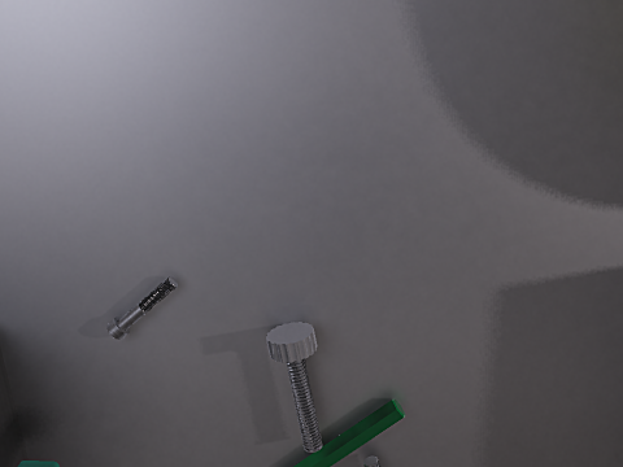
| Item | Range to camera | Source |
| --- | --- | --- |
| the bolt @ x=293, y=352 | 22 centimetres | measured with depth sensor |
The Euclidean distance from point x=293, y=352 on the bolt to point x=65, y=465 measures 10.2 centimetres.
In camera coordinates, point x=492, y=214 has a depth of 22.6 centimetres.
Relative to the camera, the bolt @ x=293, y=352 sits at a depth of 22 centimetres.
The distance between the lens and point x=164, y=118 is 21.2 centimetres.
